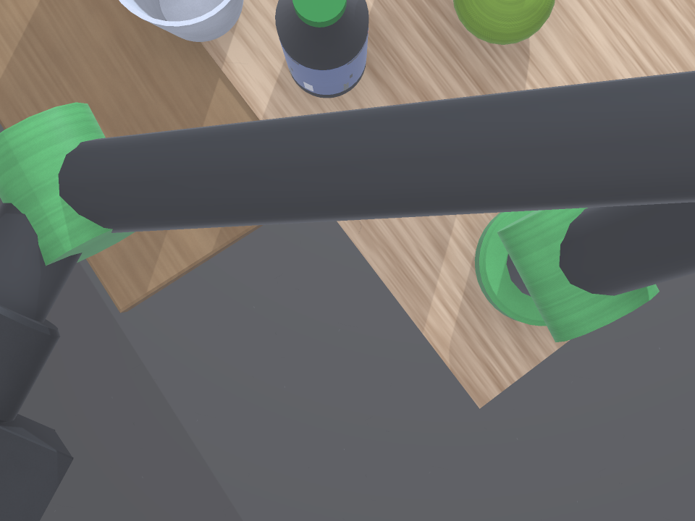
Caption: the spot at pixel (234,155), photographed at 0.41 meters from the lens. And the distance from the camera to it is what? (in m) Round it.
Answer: 0.41
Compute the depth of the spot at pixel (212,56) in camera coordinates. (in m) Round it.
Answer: 0.62
